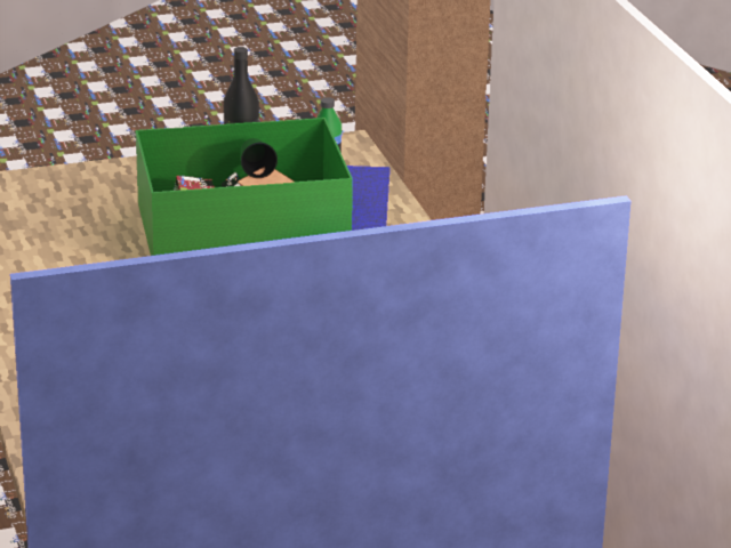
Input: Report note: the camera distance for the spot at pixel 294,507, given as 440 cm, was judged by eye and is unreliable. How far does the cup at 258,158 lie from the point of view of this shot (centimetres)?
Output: 462
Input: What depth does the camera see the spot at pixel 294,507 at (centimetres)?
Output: 370
